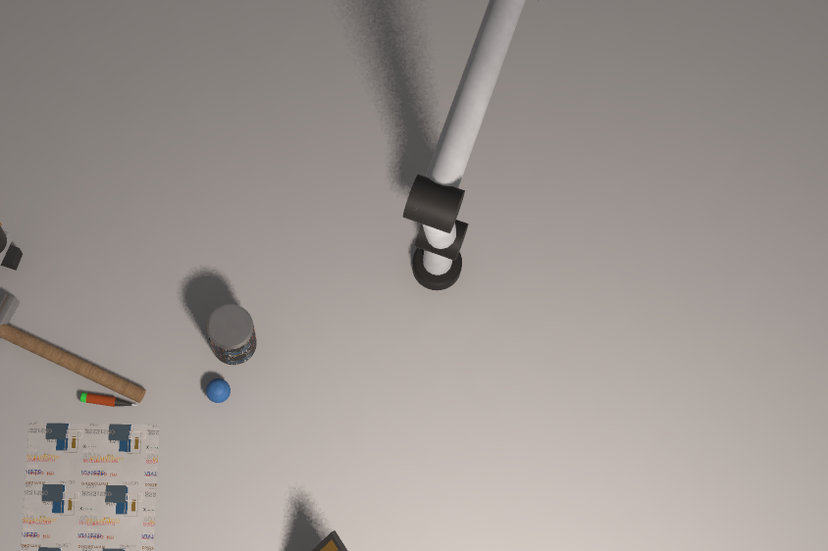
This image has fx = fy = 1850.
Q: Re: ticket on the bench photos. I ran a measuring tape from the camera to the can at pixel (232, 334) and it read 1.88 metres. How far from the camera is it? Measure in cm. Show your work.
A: Distance ≈ 188.0 cm (as stated)
So the depth is 188.0 cm.
